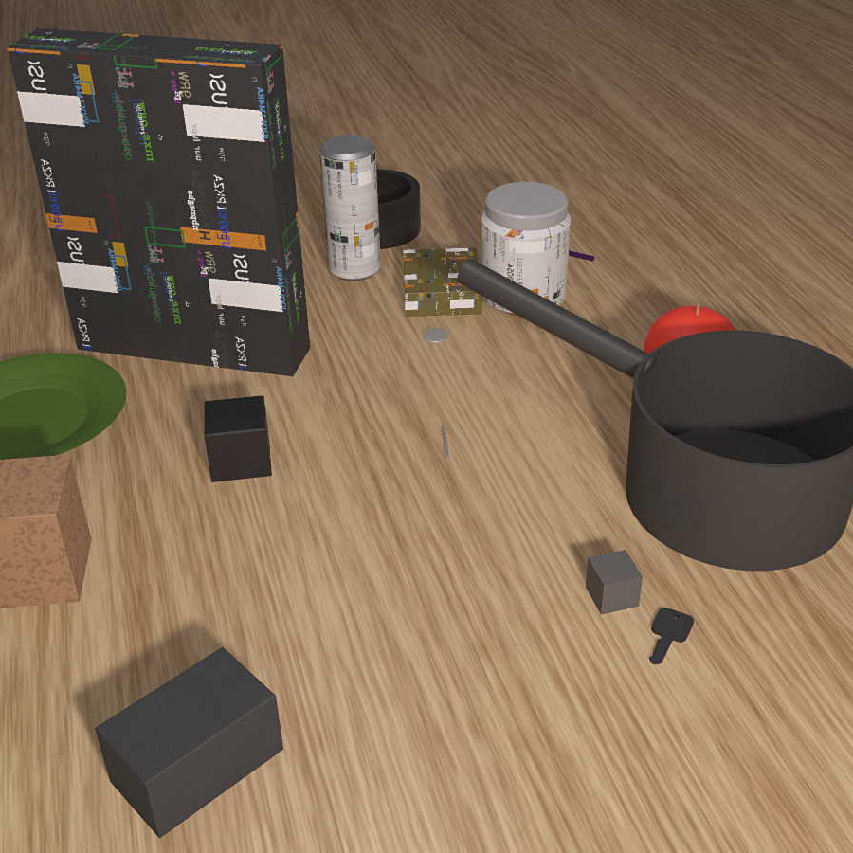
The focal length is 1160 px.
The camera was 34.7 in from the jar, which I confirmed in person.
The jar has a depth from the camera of 34.7 in.
